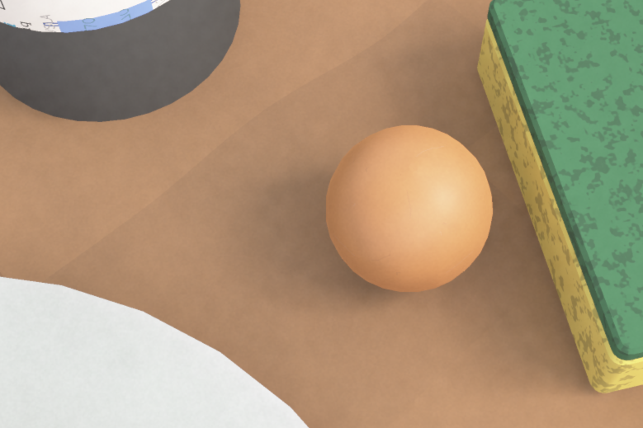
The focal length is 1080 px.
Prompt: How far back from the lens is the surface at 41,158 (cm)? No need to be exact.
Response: 29 centimeters

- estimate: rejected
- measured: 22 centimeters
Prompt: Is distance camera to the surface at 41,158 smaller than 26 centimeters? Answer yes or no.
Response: yes

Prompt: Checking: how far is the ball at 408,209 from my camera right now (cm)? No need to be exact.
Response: 18 centimeters

